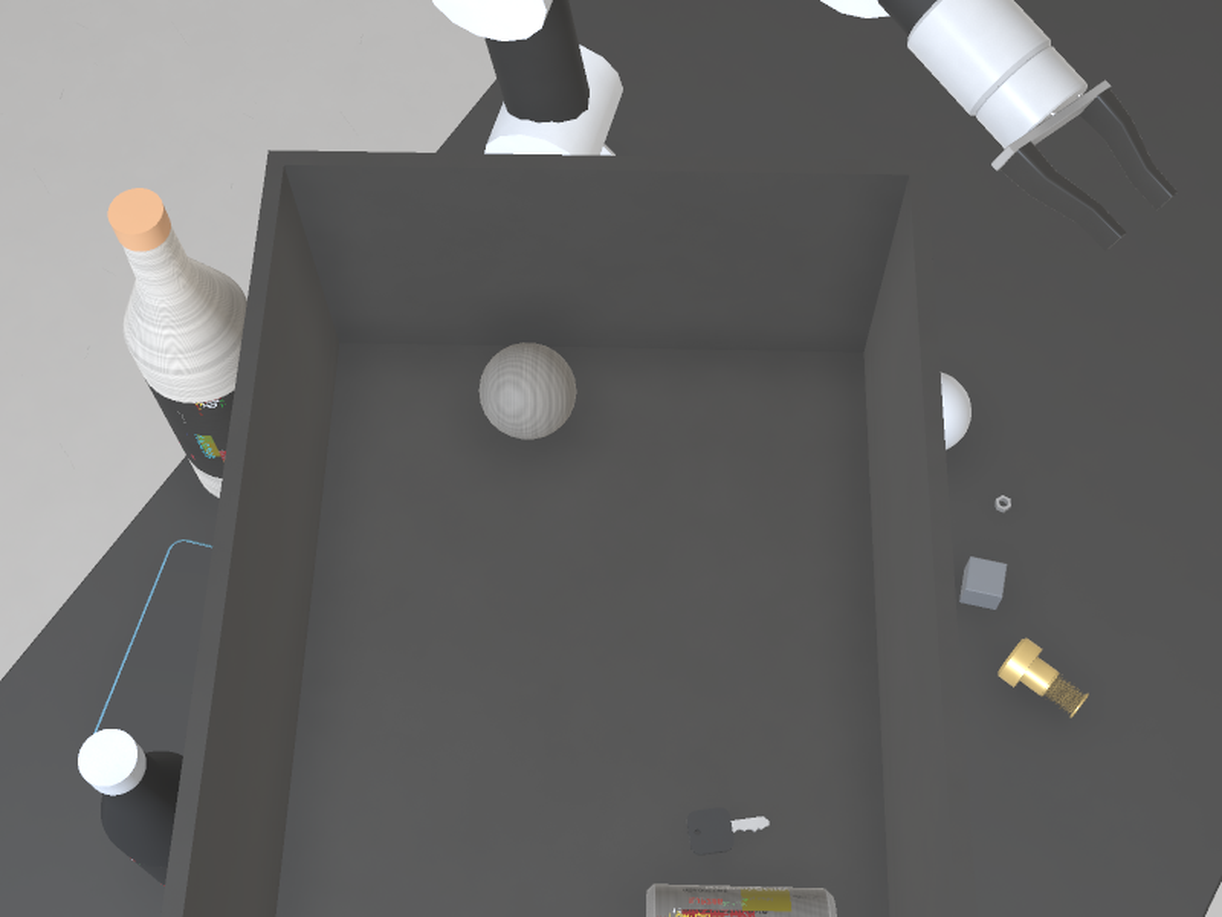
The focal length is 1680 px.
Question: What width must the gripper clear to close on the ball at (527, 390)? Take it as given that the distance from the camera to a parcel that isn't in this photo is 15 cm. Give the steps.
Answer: Distance from the camera ≈ 113.7 cm
Opposite edges: (480, 390), (575, 390)
Span in the image = 575 − 480 = 95 px
True span = distance from the camera × span in the image ÷ focal length = 113.7 × 95 ÷ 1680 = 6.4 cm
